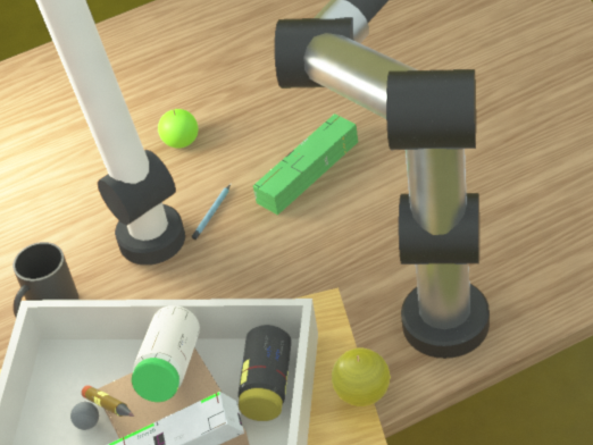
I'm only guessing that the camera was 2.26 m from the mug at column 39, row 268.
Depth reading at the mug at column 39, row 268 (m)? About 1.95 m.
